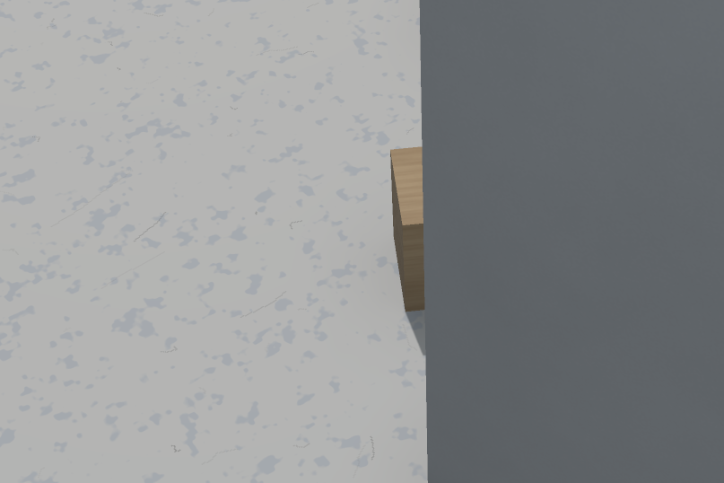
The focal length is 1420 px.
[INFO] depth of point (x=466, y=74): 0.313 m
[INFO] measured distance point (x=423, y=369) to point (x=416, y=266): 0.036 m
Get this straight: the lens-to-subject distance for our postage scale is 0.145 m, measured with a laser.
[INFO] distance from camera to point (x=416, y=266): 0.504 m
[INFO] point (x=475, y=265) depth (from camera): 0.356 m
